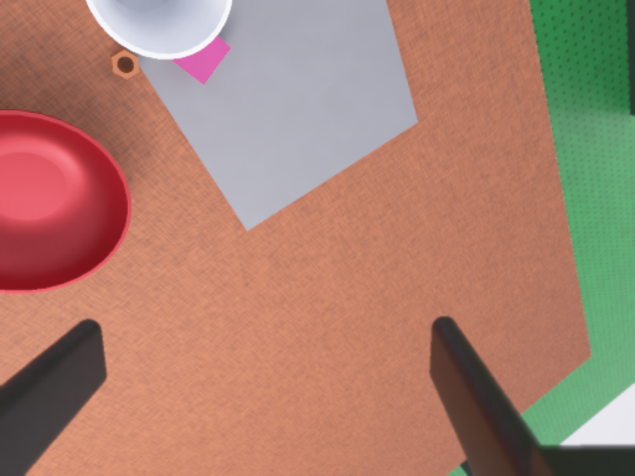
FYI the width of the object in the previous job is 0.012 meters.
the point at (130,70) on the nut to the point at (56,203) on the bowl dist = 0.13 meters
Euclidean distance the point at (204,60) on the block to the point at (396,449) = 0.79 meters
